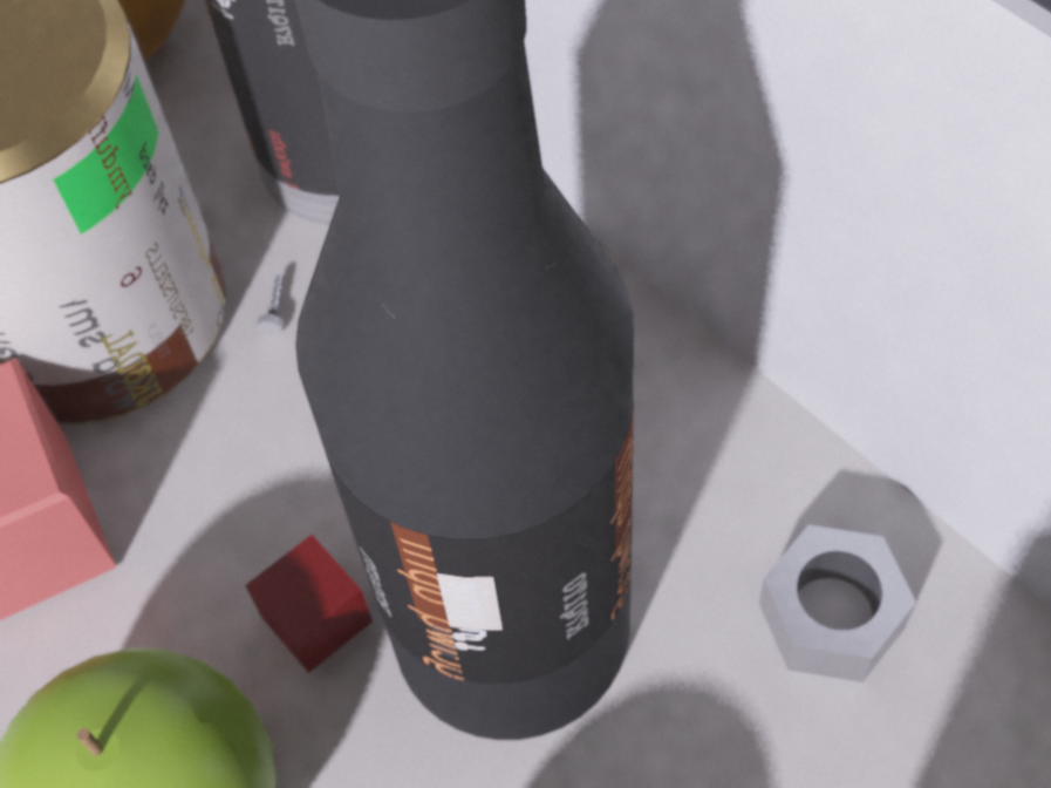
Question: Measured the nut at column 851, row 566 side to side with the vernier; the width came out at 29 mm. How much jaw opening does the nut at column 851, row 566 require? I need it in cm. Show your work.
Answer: Real size ≈ 2.9 cm (as stated)
Answer: 2.9 cm
